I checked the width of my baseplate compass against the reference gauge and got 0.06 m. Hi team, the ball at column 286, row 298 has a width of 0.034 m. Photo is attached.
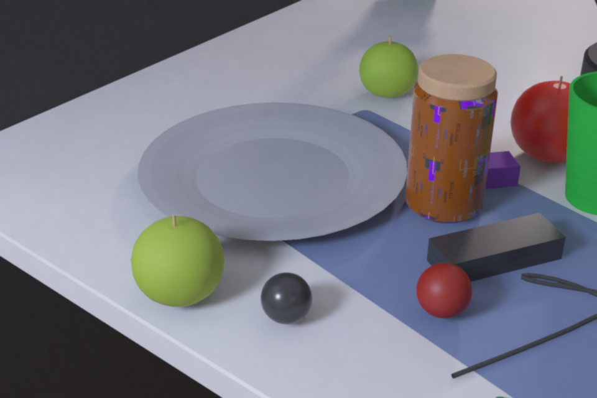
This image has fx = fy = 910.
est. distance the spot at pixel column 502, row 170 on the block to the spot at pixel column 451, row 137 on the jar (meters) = 0.103
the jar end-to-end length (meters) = 0.131
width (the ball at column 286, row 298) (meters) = 0.034
